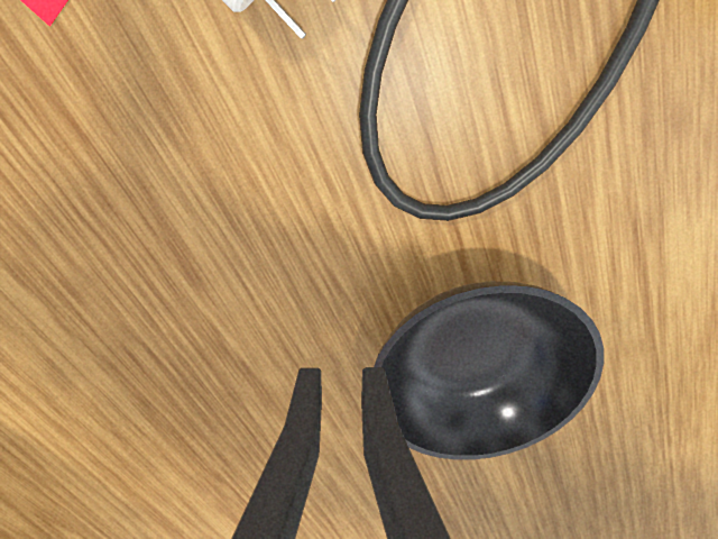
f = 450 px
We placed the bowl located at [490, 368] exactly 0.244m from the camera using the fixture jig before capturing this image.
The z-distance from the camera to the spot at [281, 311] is 0.223m.
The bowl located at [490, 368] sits 0.244m from the camera.
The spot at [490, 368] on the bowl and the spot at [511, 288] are 0.076m apart.
